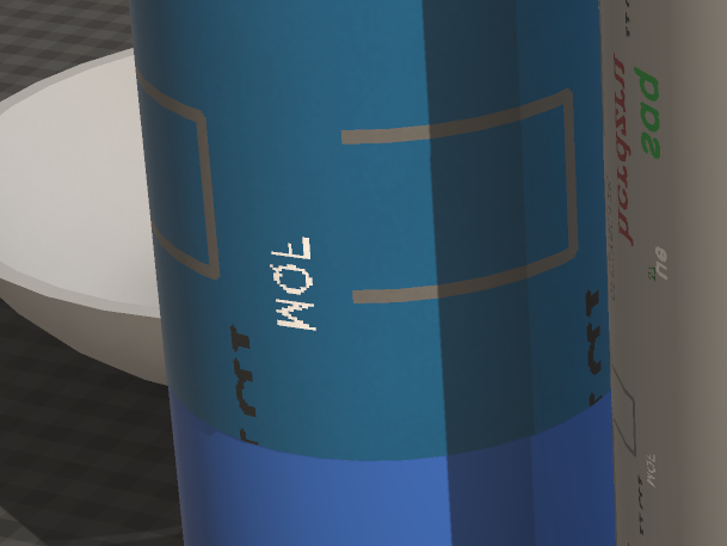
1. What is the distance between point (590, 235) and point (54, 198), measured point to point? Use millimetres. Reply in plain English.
About 157mm apart.
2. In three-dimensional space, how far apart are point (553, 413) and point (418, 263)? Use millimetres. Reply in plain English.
29mm or so.
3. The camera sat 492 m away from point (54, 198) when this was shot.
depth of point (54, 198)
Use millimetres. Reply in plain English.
About 492mm, going by the photo. Is 492 m a typo?
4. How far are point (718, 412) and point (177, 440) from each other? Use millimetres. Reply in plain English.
Somewhere around 95mm.
